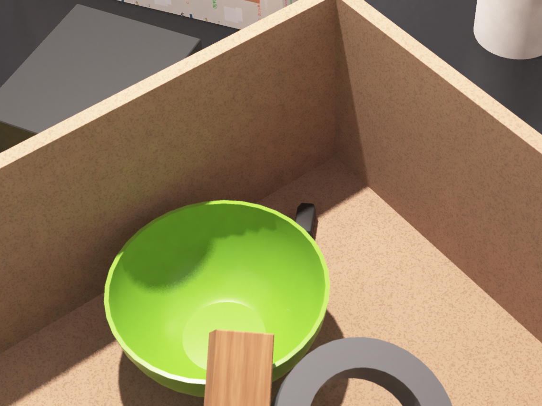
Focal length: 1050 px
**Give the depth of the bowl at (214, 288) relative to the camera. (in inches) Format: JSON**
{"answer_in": 30.5}

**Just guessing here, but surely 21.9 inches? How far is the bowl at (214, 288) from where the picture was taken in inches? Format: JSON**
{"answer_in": 30.5}

